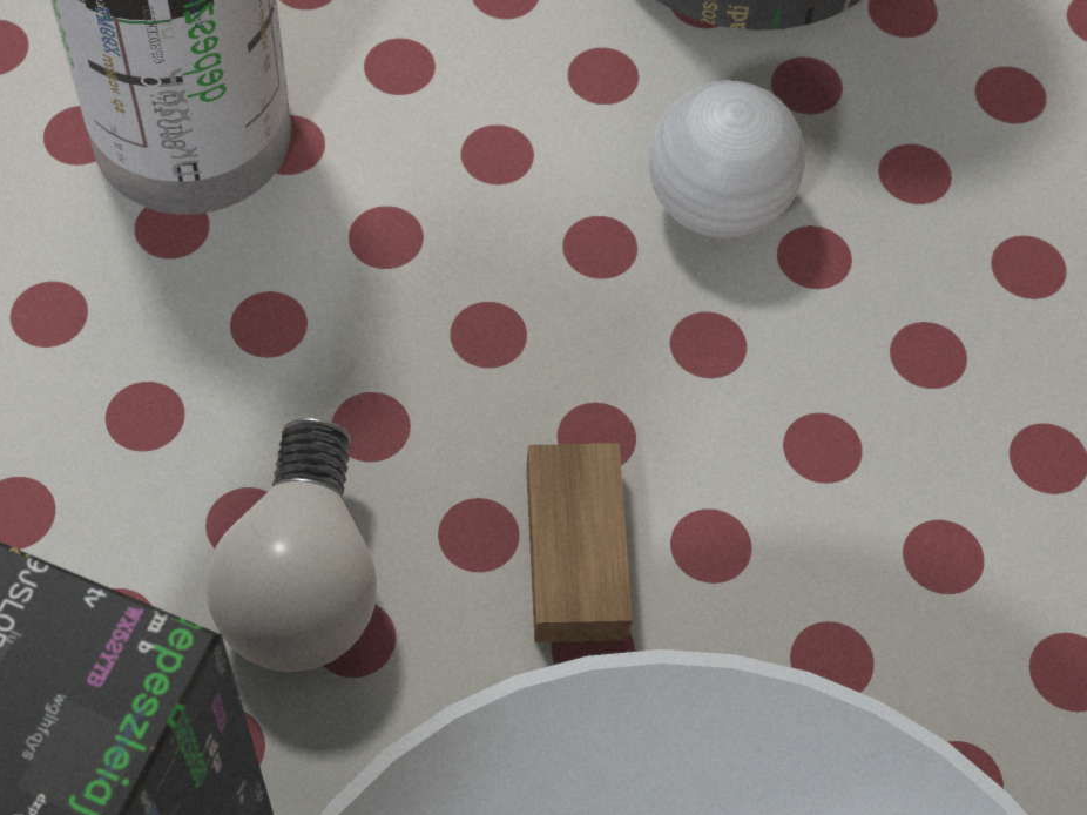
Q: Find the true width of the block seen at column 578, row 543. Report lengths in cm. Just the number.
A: 2.3
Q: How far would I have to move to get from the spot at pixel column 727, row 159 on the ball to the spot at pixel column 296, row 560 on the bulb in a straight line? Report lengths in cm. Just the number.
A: 14.8
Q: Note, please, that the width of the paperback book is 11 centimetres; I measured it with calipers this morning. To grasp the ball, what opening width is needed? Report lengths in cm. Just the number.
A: 3.9
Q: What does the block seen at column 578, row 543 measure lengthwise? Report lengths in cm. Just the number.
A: 4.8
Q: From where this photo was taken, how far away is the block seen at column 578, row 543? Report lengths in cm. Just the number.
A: 43.9
